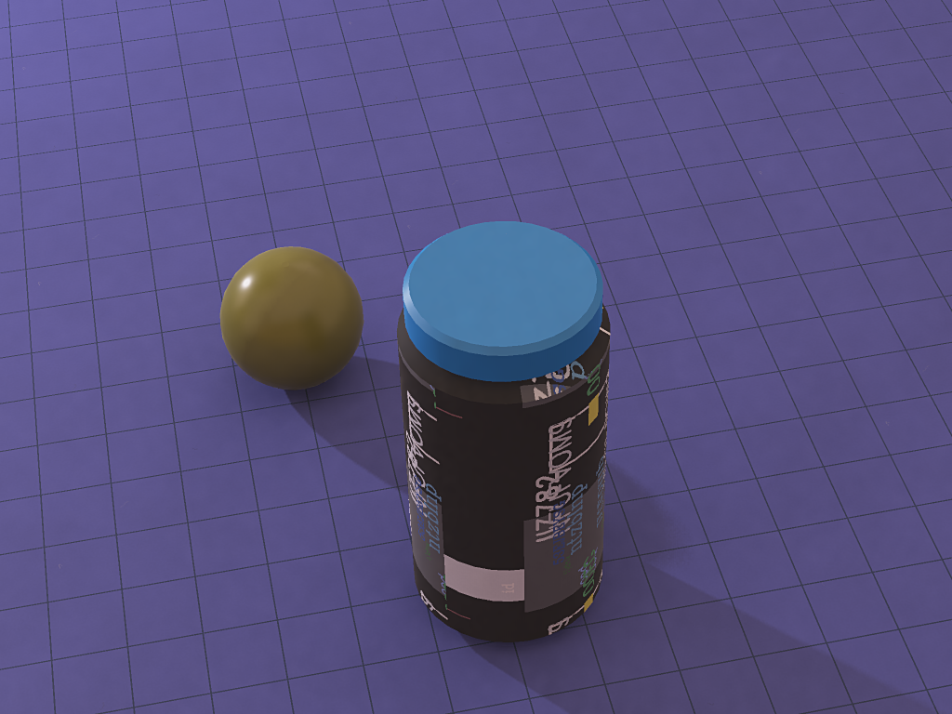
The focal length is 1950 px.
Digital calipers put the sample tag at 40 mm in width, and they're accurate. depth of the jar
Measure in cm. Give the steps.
Real span: about 6.6 cm
Opposite edges: (403, 431), (606, 431)
Apparent span = 606 - 403 = 203 px
Distance = focal length * real span / apparent span = 1950 * 6.6 / 203 = 63.4 cm
